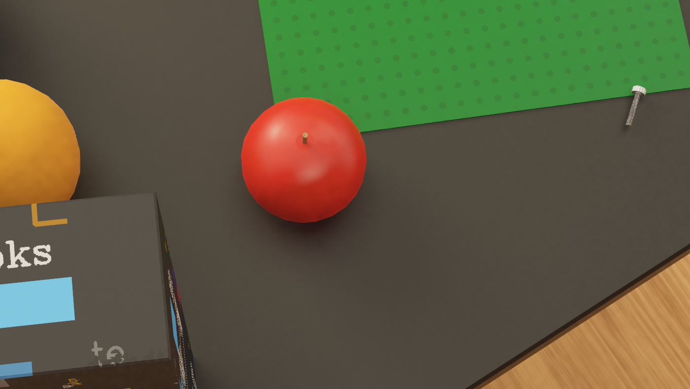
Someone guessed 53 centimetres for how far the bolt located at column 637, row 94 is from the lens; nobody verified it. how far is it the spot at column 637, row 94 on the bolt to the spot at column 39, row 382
42.2 centimetres
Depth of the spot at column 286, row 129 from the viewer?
80 centimetres
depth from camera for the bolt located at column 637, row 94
86.7 centimetres
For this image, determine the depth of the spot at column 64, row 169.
79.4 centimetres
